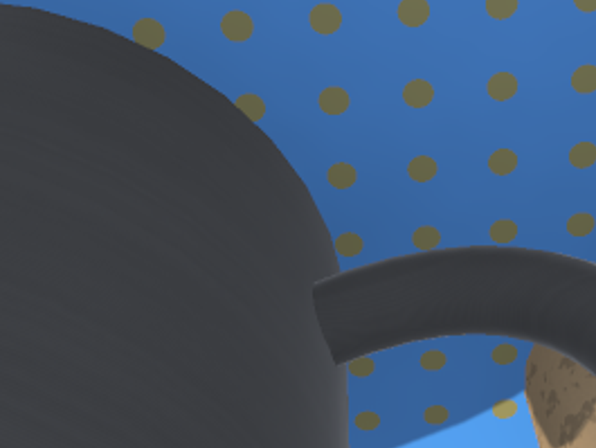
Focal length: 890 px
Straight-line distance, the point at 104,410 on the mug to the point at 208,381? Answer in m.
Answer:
0.011 m
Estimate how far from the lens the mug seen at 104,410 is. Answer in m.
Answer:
0.06 m
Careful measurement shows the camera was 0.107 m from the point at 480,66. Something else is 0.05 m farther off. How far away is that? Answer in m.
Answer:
0.157 m
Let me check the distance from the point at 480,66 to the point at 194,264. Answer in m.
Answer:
0.048 m
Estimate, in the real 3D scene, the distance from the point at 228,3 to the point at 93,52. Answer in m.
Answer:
0.017 m
